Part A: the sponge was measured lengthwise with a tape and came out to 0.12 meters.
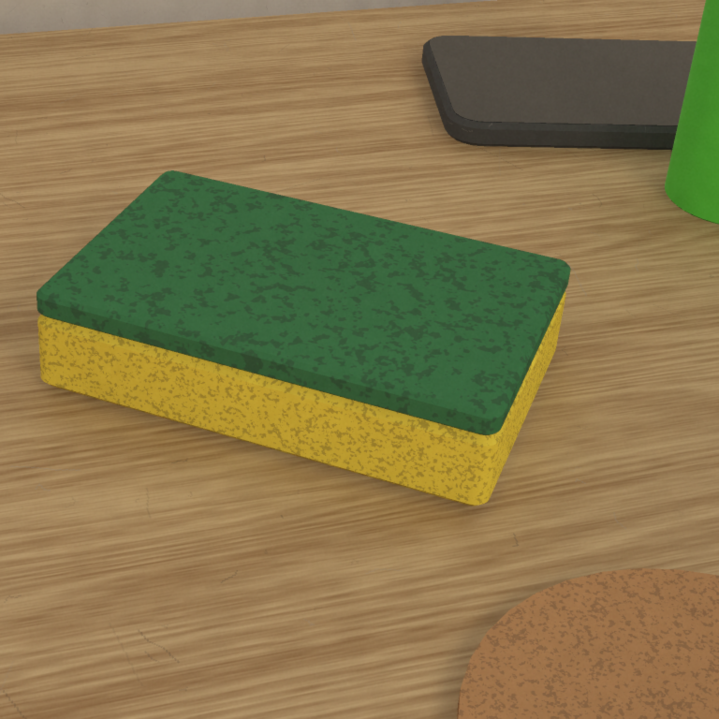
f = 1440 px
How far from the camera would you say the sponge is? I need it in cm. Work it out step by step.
Physical span: about 12.0 cm (from the question)
Endpoints: (74, 256), (538, 389)
Span in the image = sqrt((538 - 74)^2 + (389 - 256)^2) = 483 px
Distance = focal length * physical span / span in the image = 1440 * 12.0 / 483 = 35.8 cm
